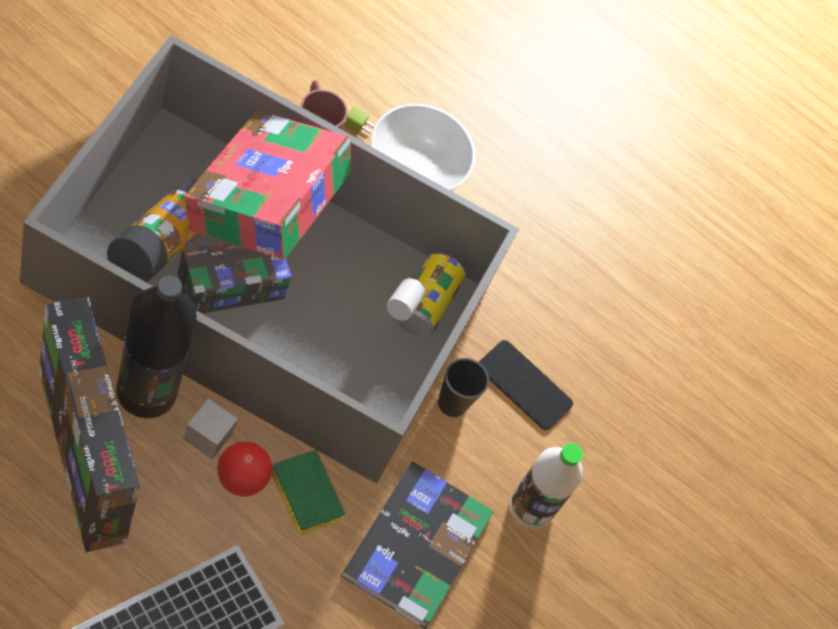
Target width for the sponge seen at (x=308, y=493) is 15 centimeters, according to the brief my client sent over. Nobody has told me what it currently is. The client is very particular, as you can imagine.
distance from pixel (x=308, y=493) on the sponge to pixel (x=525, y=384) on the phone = 40 centimeters
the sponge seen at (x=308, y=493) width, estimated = 7 centimeters
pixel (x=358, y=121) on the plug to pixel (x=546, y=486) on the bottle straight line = 72 centimeters
